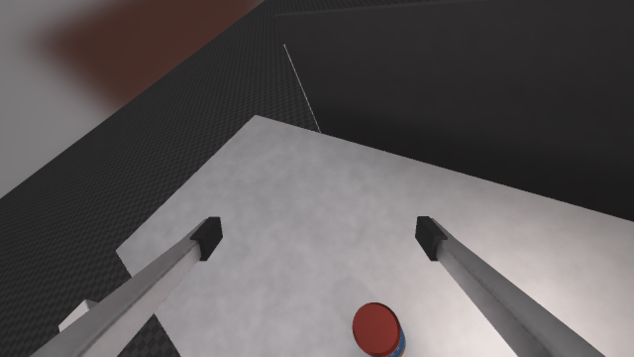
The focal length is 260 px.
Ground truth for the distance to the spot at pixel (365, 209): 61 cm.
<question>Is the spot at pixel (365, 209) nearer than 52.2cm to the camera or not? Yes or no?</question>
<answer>No.</answer>
